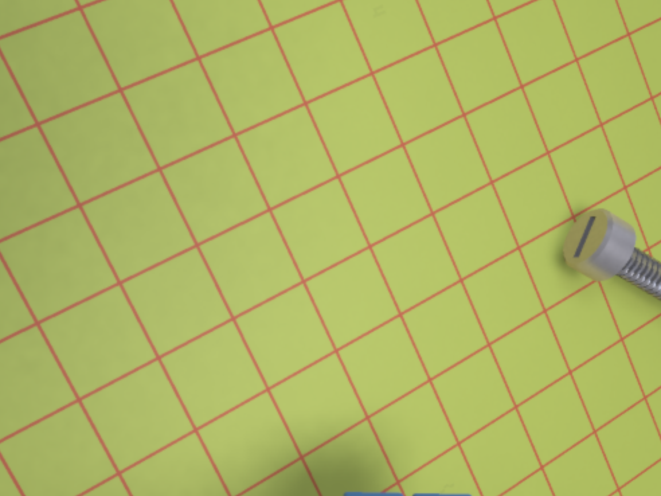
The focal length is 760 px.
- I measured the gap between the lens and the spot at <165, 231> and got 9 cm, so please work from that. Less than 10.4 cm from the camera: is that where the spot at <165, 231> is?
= Yes
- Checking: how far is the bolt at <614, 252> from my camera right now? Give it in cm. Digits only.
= 10
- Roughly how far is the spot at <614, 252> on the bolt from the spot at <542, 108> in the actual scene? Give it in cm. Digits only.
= 2.3
